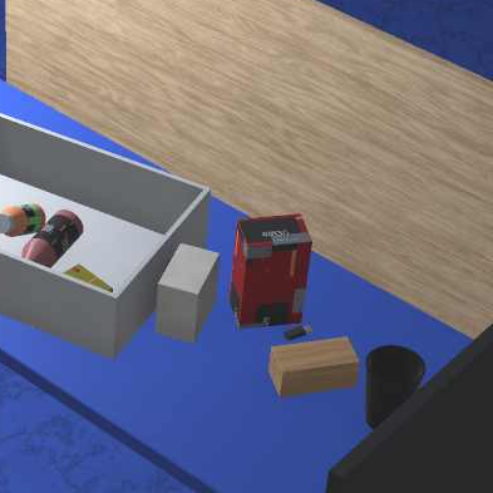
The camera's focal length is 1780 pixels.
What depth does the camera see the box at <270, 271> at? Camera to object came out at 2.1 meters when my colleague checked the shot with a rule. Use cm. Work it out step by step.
Depth = 210.0 cm (given)
So the depth is 210.0 cm.
